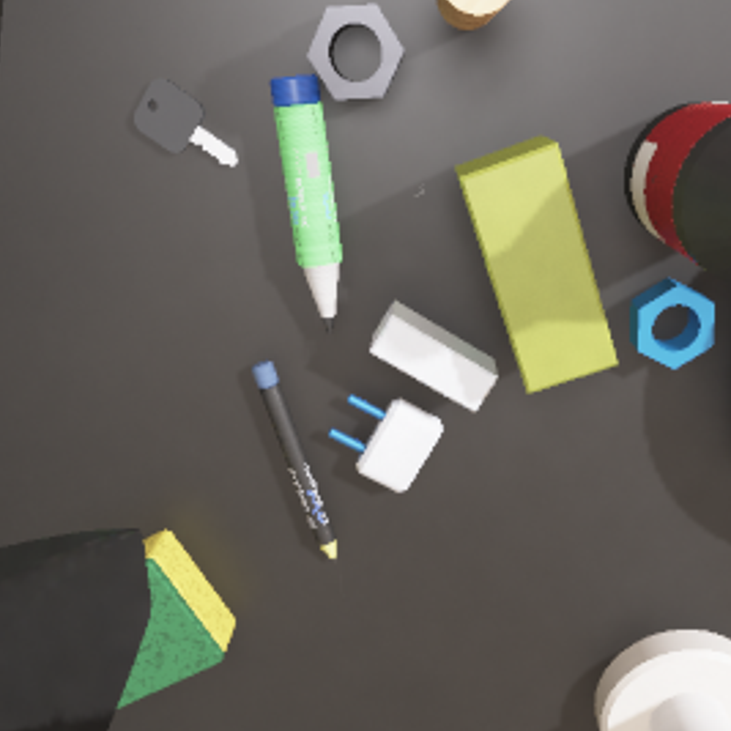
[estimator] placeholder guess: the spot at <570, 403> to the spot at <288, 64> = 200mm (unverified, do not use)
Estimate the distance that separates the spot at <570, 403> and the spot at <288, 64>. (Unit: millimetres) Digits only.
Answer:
189
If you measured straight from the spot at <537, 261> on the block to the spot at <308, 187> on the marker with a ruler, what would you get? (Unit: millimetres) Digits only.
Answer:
98
